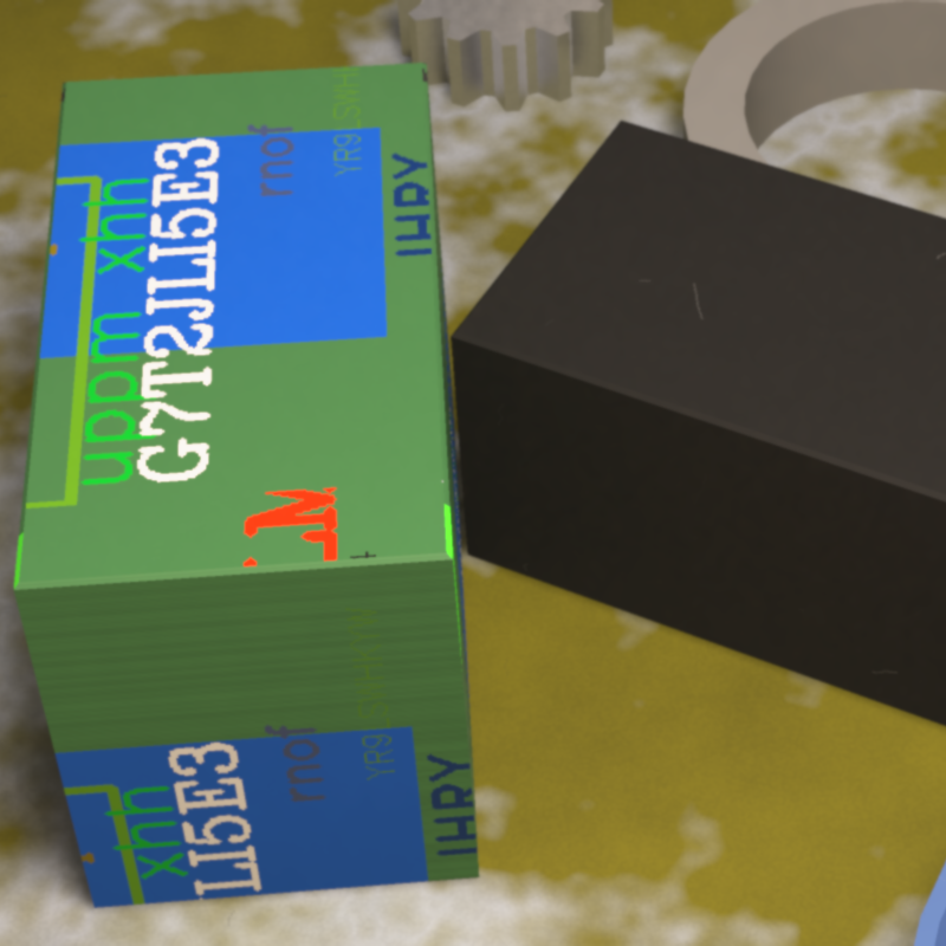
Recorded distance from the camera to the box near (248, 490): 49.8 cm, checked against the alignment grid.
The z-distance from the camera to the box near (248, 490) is 49.8 cm.
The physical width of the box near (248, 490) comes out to 7.7 cm.
